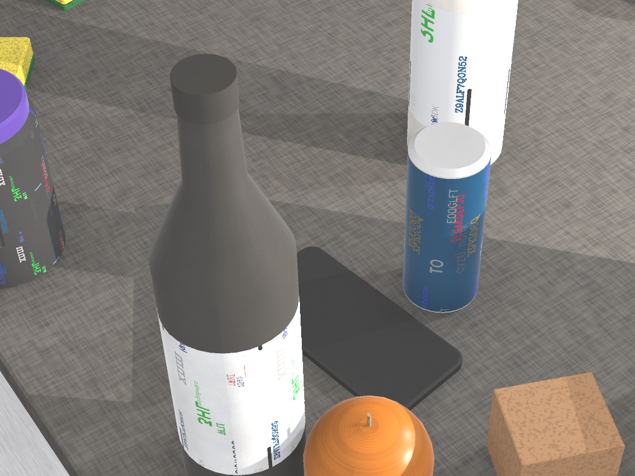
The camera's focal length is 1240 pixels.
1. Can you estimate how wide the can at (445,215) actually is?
5.2 cm
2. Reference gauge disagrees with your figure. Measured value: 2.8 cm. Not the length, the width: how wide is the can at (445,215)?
2.8 cm
